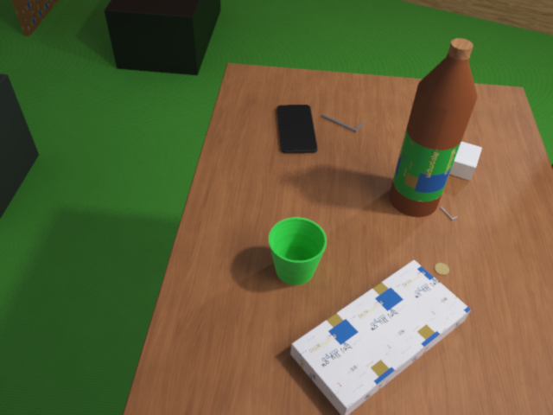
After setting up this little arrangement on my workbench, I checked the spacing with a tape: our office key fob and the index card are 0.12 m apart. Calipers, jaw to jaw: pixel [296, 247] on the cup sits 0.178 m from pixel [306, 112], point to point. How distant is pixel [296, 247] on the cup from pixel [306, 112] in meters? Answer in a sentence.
The answer is 0.178 meters.
